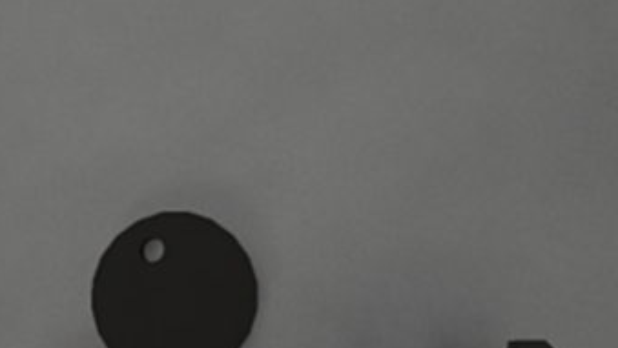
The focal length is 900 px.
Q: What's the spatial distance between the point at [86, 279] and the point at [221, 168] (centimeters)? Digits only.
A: 2.9
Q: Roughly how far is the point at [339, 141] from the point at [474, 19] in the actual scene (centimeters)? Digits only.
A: 3.1
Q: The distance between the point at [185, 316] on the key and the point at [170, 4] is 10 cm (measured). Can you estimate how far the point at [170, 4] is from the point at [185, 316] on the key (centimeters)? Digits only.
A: 10
